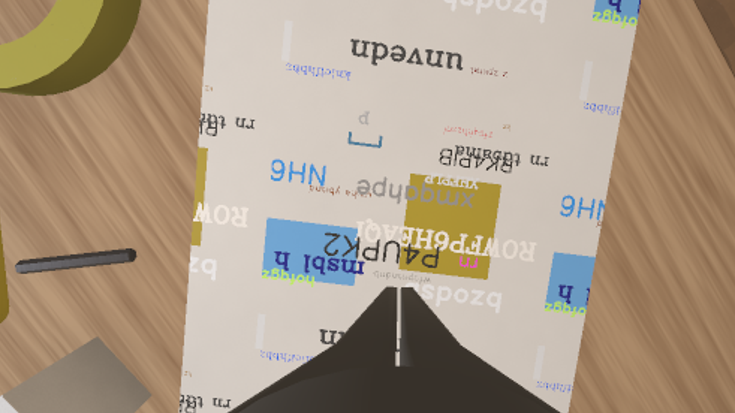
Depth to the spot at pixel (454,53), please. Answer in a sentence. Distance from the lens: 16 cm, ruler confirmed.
It's 16 cm, as stated.
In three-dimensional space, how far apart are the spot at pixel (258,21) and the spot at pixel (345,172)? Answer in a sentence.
It comes to 6.6 cm.
